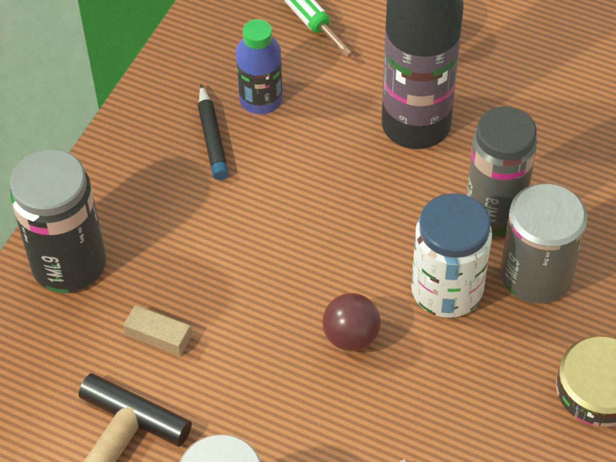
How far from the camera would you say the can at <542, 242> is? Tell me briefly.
146 cm from the camera.

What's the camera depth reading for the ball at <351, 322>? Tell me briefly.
Approximately 147 cm.

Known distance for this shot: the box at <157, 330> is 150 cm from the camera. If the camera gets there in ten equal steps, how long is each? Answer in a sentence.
That comes to 15 cm.

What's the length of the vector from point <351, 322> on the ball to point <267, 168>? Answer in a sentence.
I get 24 cm.

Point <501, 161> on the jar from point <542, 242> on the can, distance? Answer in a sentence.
I get 9 cm.

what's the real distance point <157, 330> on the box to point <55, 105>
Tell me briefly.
97 cm

